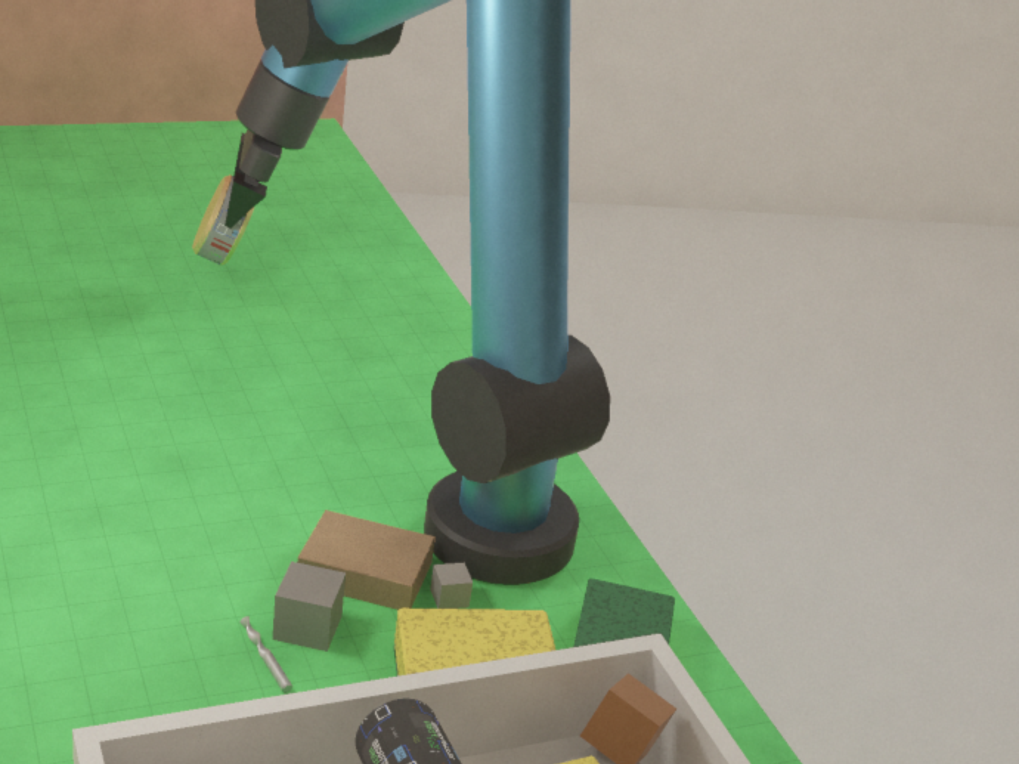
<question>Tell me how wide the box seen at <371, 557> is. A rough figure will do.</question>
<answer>approx. 10 centimetres</answer>
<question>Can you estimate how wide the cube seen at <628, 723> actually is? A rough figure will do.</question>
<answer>approx. 4 centimetres</answer>
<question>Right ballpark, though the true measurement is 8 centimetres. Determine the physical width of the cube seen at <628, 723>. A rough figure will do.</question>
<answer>8 centimetres</answer>
